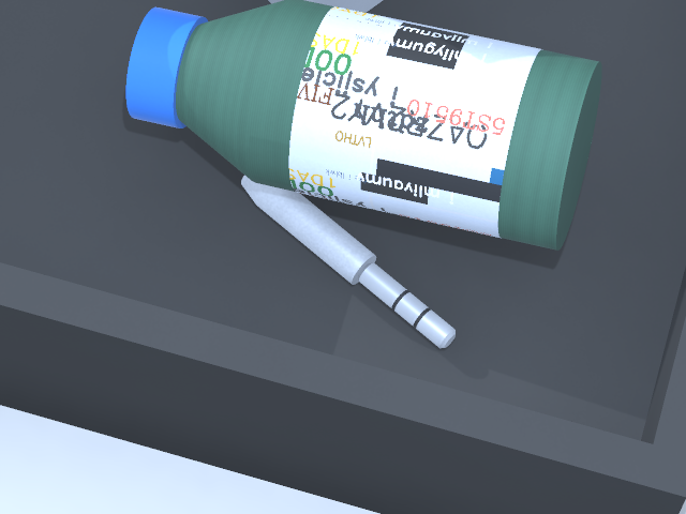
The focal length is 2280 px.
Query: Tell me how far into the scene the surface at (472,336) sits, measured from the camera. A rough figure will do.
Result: 24 inches
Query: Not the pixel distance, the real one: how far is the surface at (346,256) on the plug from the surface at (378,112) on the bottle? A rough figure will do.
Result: 2 inches
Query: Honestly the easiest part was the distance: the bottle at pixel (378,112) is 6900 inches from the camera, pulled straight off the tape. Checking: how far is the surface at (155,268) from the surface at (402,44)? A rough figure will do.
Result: 4 inches
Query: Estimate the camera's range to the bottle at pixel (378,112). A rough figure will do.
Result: I think there's been a mix-up: it looks like 22 inches, not 6900 inches.
